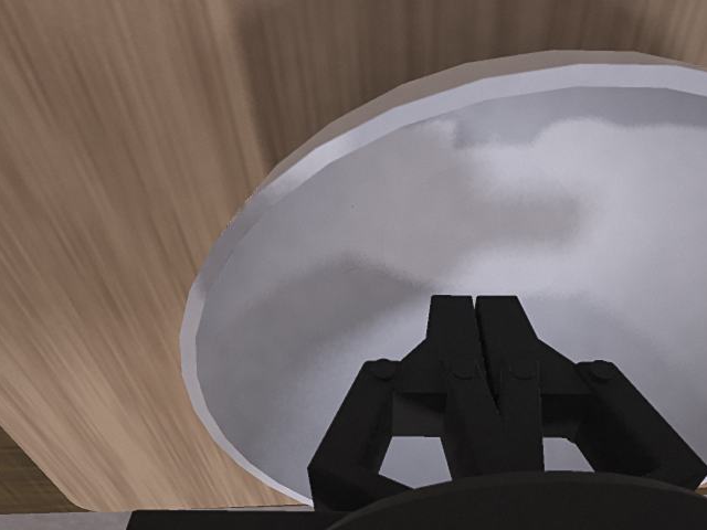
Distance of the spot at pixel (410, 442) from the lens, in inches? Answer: 6.7 inches
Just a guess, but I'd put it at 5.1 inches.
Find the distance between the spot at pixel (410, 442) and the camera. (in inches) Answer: 6.7 inches
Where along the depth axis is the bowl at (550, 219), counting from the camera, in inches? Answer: 5.8 inches
